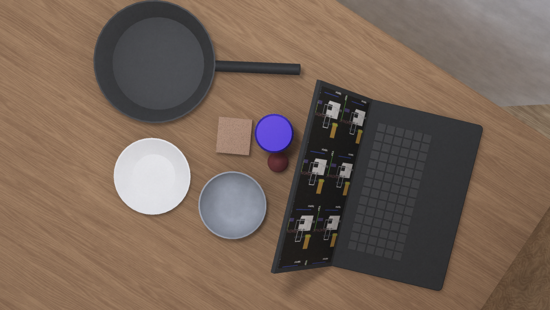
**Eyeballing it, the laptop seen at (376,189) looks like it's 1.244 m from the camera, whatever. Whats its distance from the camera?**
1.293 m.

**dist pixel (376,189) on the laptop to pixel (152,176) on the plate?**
0.46 m.

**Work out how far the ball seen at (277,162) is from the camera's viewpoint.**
1.259 m.

